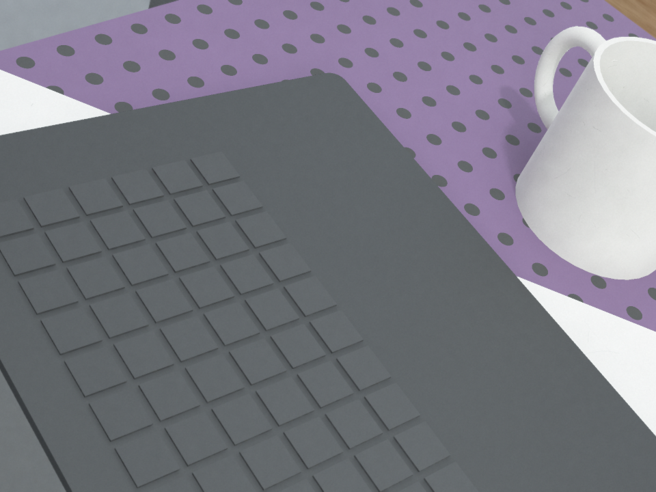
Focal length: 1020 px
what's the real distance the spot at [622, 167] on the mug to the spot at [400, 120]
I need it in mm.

124 mm.

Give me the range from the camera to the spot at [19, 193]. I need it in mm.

400 mm.

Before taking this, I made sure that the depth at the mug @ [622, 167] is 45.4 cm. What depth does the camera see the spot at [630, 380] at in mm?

453 mm.

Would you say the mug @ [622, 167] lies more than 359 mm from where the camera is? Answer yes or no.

Yes.

